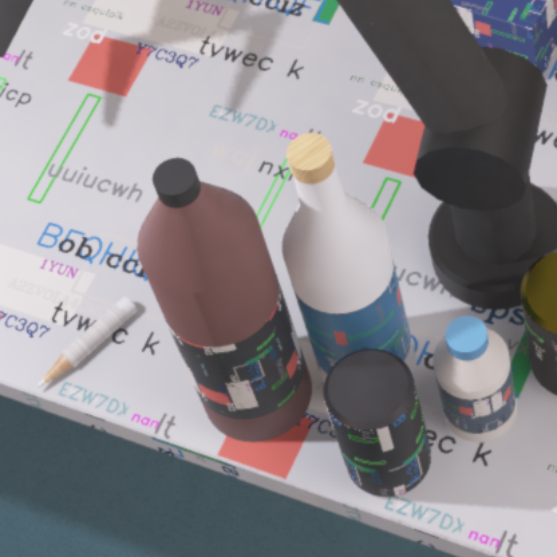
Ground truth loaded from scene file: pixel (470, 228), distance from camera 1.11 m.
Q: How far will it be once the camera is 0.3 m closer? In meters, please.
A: 0.81 m
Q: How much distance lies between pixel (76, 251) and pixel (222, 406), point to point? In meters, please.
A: 0.17 m
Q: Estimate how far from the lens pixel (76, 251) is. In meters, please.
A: 1.22 m
